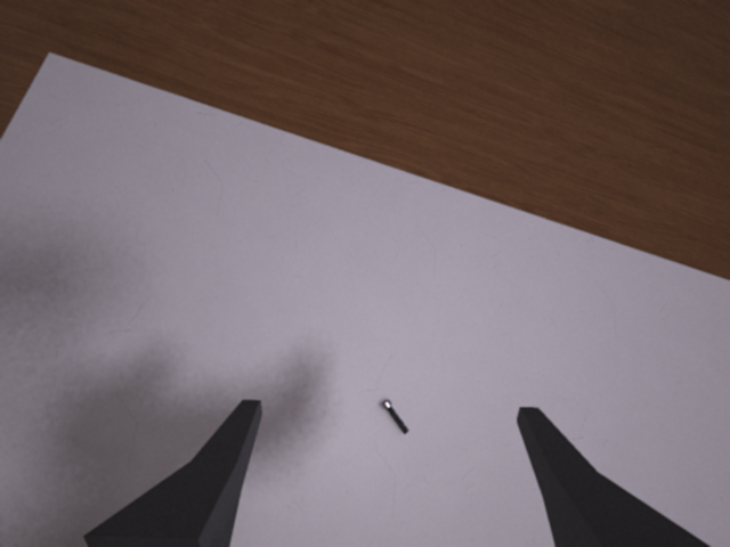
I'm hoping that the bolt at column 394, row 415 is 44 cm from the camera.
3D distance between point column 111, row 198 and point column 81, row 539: 26.2 cm.
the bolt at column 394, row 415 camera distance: 37.5 cm.
